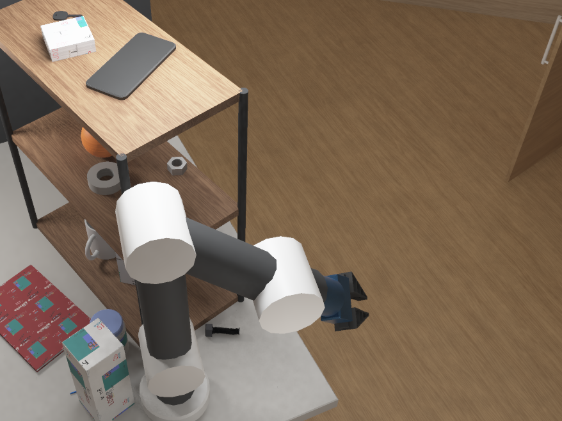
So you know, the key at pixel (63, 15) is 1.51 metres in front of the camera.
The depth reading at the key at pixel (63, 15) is 1.51 metres.
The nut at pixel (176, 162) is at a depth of 1.65 metres.
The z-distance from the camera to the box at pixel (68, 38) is 1.41 metres.
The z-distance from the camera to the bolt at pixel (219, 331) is 1.72 metres.
